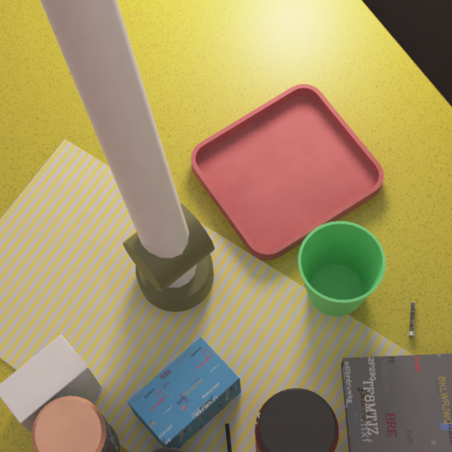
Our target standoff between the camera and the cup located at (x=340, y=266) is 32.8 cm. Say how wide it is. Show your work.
Depth ≈ 103.2 cm
Edge pixels: (308, 294), (370, 232)
Apparent size = sqrt((370 - 308)^2 + (294 - 232)^2) = 88 px
Focal length ≈ 980 px
Real size = depth * apparent size / focal length = 103.2 * 88 / 980 = 9.3 cm
